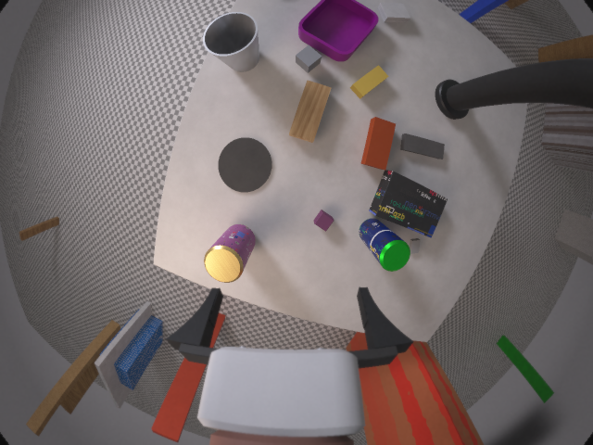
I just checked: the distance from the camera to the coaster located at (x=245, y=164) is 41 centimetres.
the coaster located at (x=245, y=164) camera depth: 41 centimetres.
